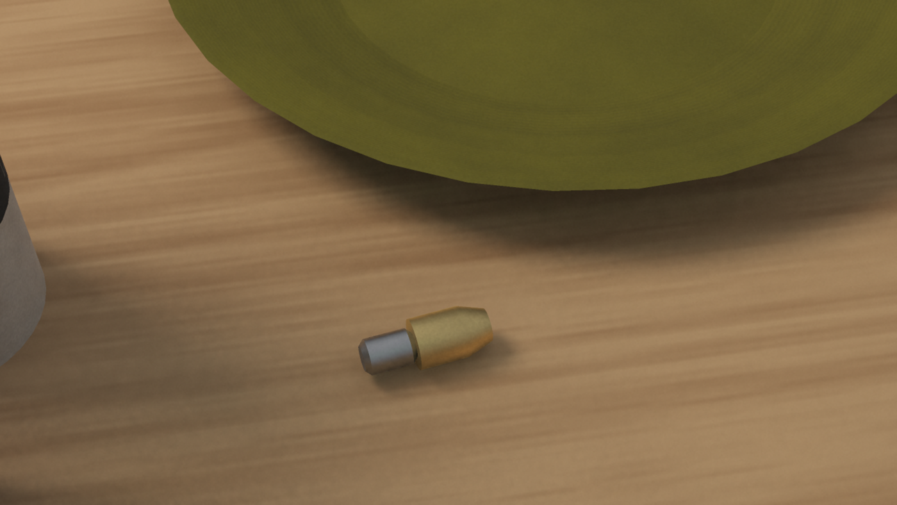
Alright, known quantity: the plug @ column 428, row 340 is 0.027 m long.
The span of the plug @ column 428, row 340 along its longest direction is 0.027 m.
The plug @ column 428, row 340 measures 0.011 m across.
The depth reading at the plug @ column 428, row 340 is 0.272 m.
